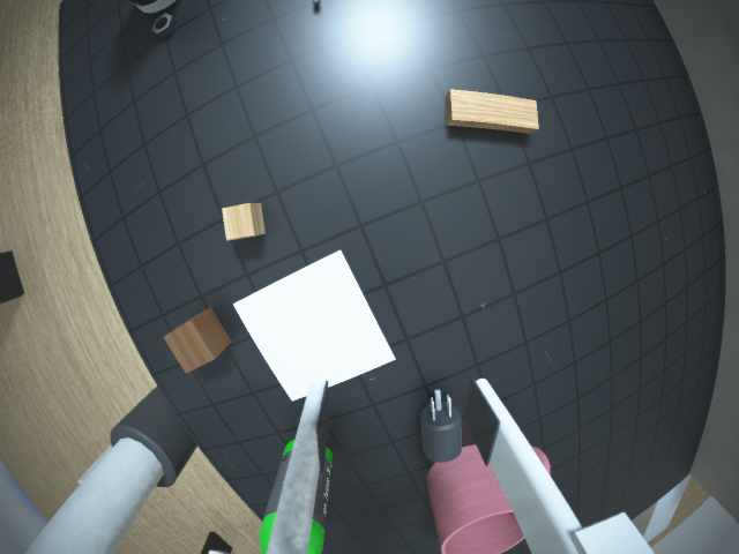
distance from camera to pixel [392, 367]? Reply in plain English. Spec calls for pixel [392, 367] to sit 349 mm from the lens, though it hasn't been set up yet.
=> Relative to the camera, pixel [392, 367] sits at a depth of 245 mm.
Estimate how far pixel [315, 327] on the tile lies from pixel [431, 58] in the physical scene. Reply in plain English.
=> A string stretched from pixel [315, 327] on the tile to pixel [431, 58] would measure 219 mm.
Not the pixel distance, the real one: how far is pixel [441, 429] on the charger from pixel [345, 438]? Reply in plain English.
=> The straight-line distance between pixel [441, 429] on the charger and pixel [345, 438] is 90 mm.
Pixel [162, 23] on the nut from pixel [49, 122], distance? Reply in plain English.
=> From pixel [162, 23] on the nut to pixel [49, 122] it is 1575 mm.
